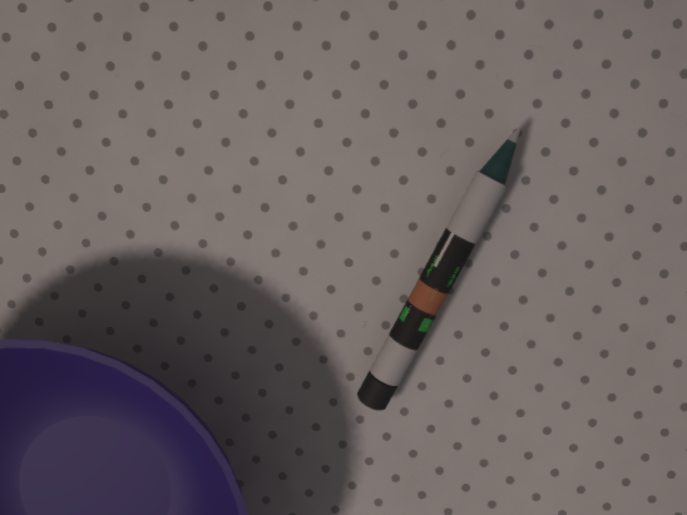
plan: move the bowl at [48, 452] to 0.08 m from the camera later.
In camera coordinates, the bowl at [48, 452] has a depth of 0.34 m.
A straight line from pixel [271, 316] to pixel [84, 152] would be 0.1 m long.
